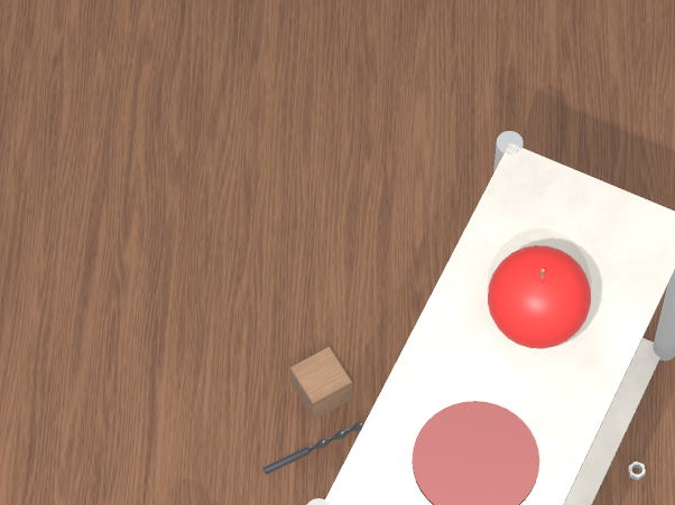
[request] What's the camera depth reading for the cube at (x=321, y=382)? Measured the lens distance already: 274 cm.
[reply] 274 cm
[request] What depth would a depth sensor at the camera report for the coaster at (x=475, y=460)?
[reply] 241 cm
